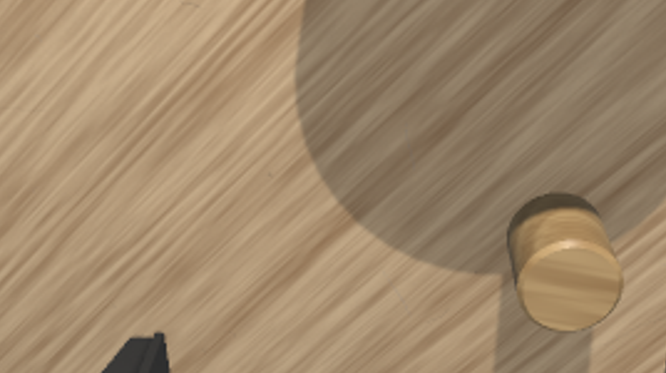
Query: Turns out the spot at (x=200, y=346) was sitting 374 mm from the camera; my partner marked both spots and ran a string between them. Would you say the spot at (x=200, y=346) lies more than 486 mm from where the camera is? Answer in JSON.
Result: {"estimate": false}
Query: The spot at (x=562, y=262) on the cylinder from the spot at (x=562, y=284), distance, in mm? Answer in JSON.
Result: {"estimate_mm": 8}
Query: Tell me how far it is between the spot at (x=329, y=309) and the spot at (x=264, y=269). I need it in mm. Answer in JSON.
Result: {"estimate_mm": 28}
